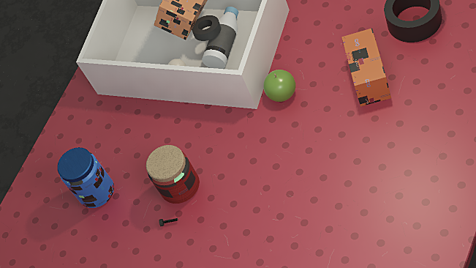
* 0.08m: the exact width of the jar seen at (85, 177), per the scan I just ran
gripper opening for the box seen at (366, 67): 0.06m
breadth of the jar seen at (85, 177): 0.08m
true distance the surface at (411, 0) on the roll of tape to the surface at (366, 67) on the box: 0.23m
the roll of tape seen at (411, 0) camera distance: 2.04m
